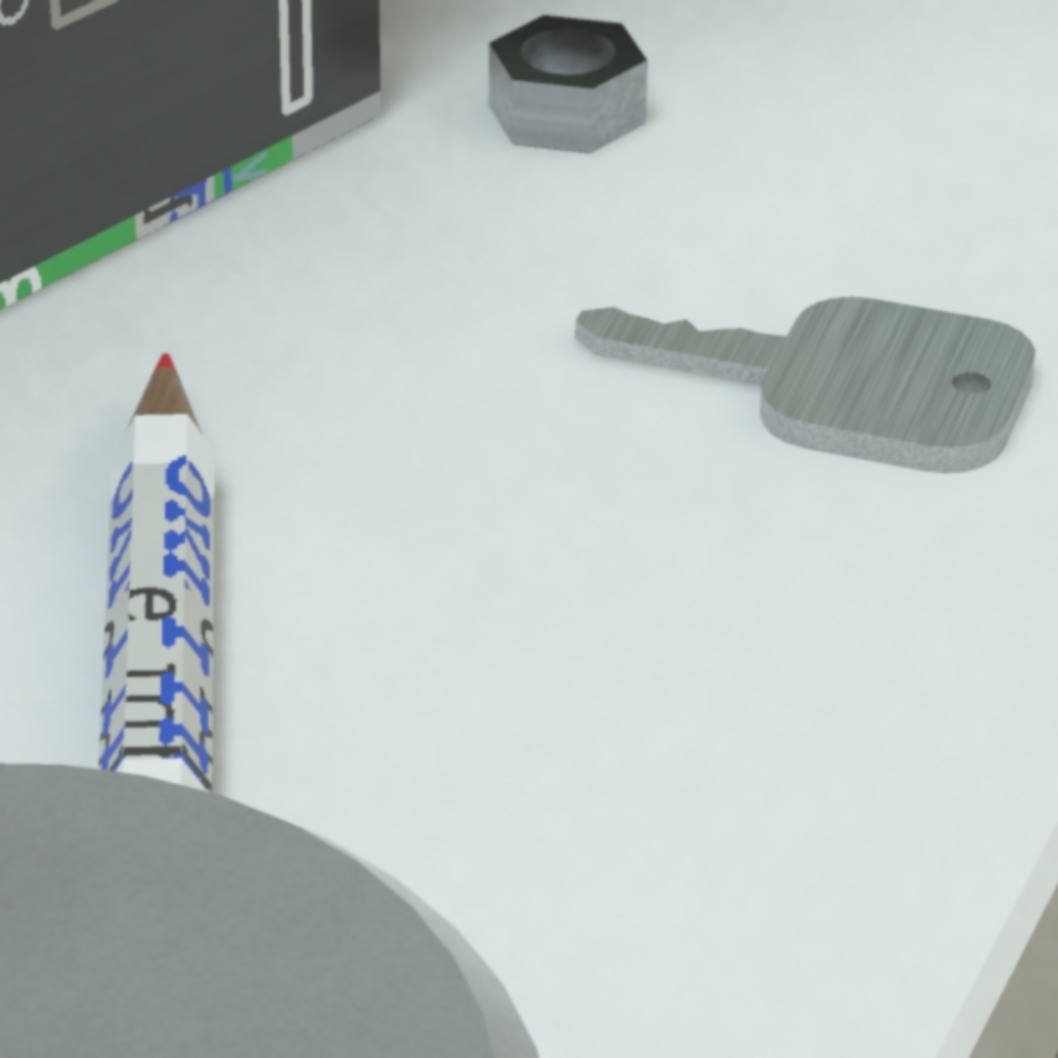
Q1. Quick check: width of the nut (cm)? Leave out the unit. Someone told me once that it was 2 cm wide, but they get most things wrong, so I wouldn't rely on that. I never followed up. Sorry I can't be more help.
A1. 1.8

